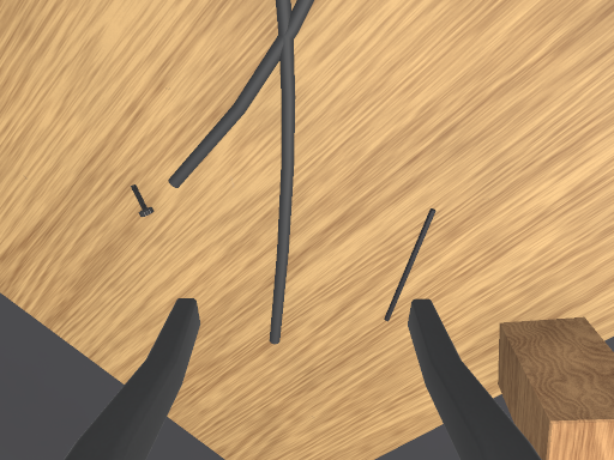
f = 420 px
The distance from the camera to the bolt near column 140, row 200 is 211mm.
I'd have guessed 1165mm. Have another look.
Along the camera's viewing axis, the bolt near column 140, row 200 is 211mm out.
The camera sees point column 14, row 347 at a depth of 270mm.
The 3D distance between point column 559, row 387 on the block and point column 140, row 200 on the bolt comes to 213mm.
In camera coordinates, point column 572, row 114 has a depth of 177mm.
